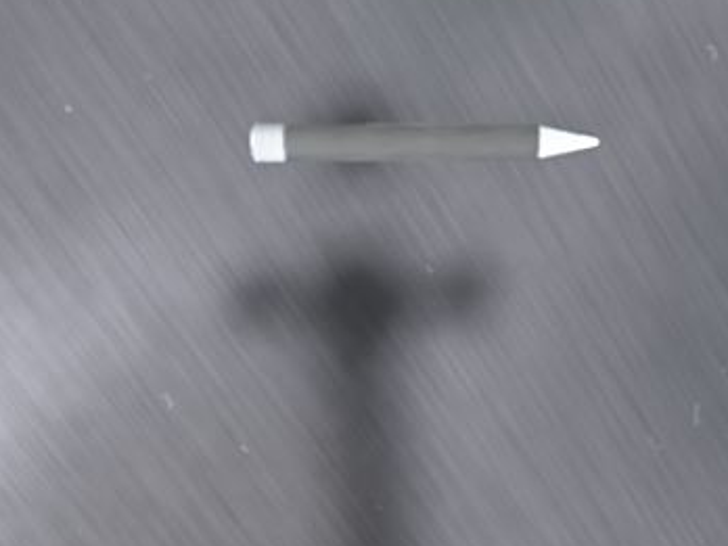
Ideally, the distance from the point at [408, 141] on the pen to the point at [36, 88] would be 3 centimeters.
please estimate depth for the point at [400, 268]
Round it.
22 centimeters

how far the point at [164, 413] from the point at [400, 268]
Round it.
8 centimeters

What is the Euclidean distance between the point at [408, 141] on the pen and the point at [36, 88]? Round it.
10 centimeters

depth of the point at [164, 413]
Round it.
22 centimeters

